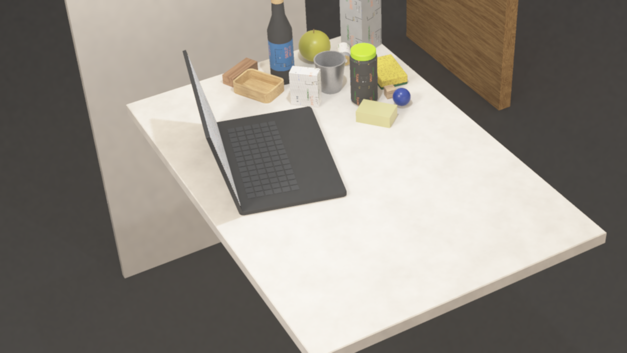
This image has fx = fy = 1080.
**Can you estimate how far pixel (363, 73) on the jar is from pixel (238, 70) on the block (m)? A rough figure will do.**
0.3 m

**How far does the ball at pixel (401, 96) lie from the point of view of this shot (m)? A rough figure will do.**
2.5 m

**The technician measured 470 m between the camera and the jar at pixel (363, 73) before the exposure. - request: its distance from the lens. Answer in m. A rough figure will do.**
About 2.5 m, going by the photo. Is 470 m a typo?

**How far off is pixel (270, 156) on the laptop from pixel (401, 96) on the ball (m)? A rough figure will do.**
0.4 m

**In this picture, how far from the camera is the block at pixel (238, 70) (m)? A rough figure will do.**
2.6 m

